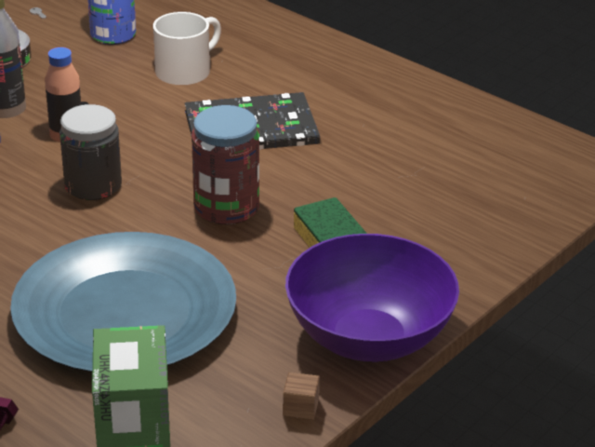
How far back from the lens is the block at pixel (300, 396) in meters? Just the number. 1.6
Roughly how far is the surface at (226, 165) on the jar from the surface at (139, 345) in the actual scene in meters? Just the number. 0.45
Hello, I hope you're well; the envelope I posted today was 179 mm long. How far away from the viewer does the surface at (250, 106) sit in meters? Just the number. 2.12
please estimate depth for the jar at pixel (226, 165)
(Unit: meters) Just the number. 1.85
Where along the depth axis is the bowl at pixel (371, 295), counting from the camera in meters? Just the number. 1.78
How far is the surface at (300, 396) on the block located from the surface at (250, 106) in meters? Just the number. 0.63
